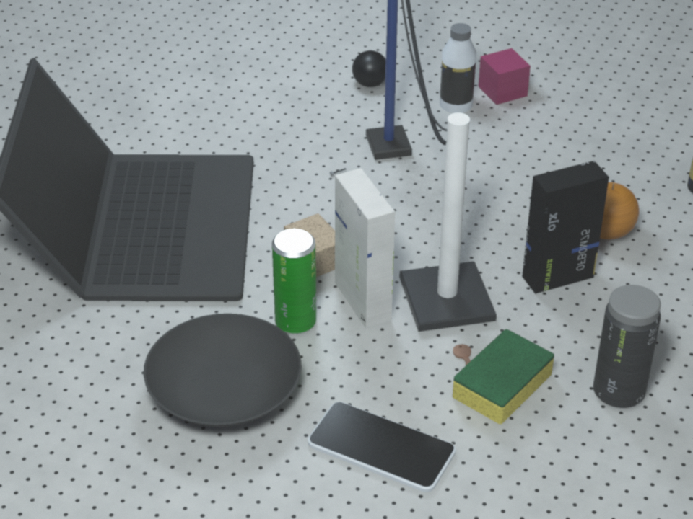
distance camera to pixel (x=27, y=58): 230cm
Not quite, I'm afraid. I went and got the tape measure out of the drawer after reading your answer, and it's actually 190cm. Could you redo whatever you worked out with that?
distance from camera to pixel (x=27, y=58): 190cm
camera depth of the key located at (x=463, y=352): 148cm
